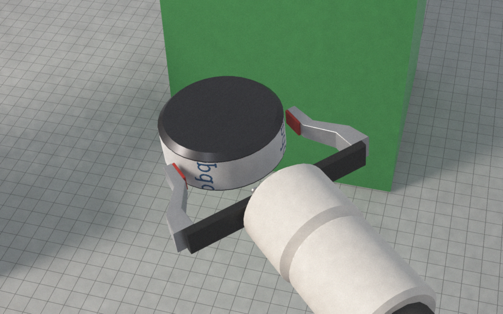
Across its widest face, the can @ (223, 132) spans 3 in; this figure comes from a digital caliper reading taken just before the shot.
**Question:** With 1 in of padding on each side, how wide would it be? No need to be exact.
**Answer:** 5 in

